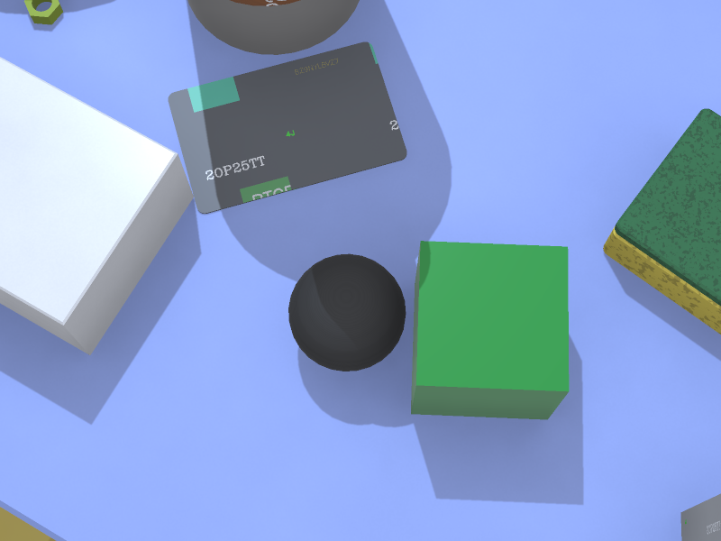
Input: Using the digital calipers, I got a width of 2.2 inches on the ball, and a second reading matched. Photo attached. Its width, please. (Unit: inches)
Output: 2.2 inches wide.
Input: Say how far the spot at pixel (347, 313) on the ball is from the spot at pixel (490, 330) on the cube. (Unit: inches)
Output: It comes to 2.7 inches.
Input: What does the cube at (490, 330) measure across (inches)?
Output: 2.8 inches
